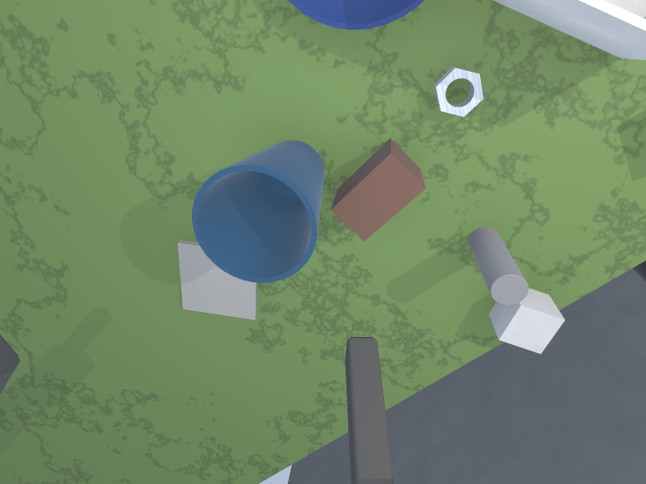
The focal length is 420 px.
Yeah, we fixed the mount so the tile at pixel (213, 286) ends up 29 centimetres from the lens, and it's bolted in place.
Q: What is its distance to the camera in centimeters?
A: 29 centimetres
